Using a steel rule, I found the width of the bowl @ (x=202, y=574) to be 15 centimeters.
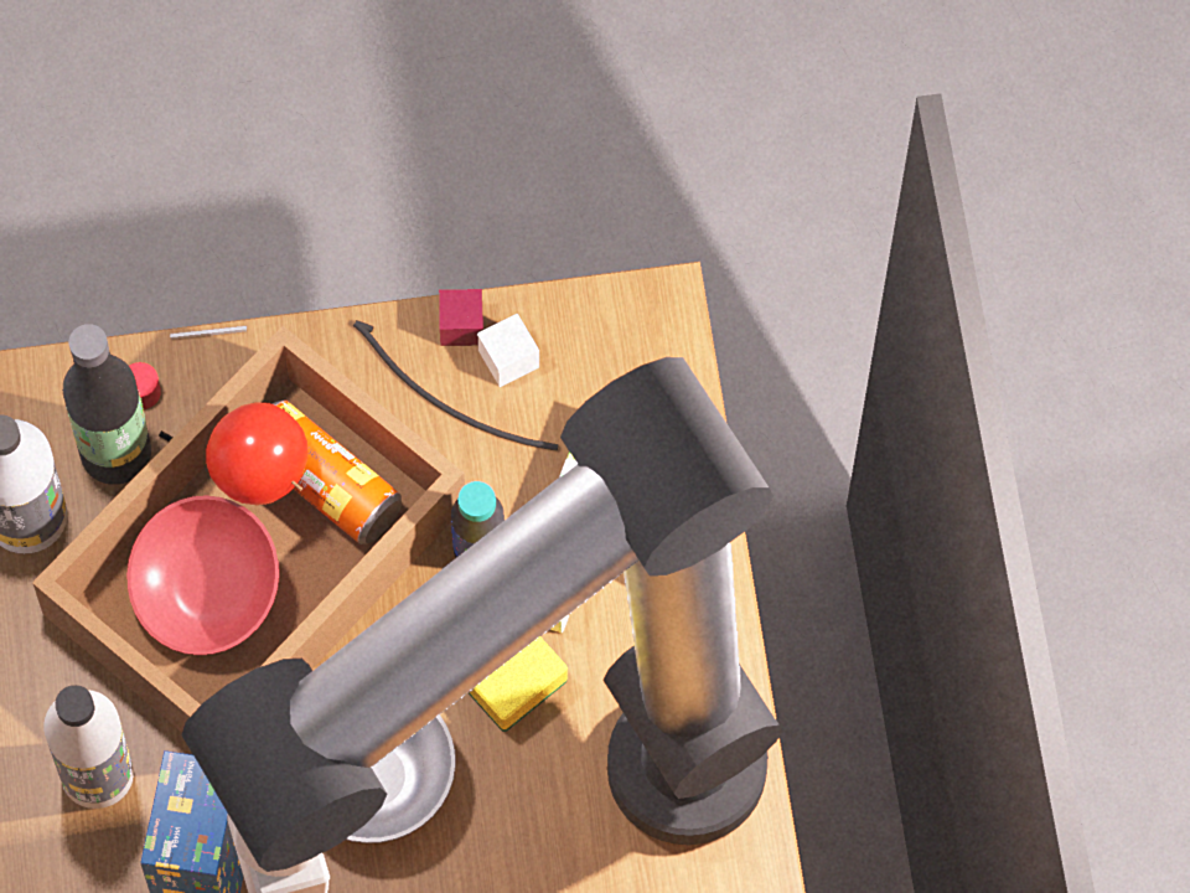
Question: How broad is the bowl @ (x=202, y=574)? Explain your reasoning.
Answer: Actual size = 15.0 cm (as stated)
Answer: 15.0 cm
